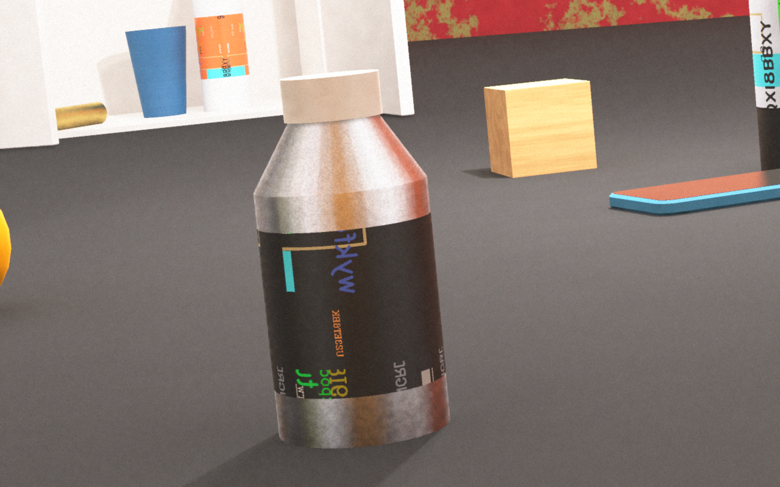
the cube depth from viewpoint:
128.6 cm
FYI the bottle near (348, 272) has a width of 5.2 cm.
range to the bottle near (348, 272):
55.7 cm
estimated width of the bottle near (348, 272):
5.2 cm
